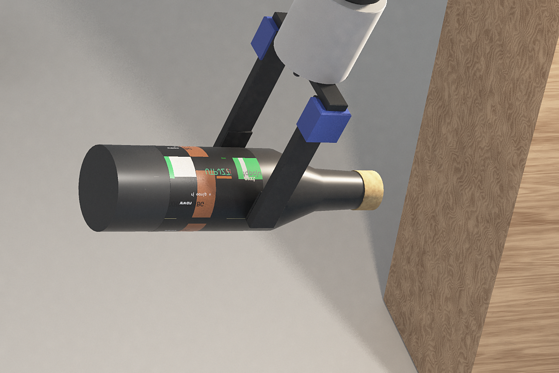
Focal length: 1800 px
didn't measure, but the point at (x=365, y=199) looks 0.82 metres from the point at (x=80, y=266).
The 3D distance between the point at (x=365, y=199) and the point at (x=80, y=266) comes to 1.35 metres.
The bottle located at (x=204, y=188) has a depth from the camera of 1.25 metres.
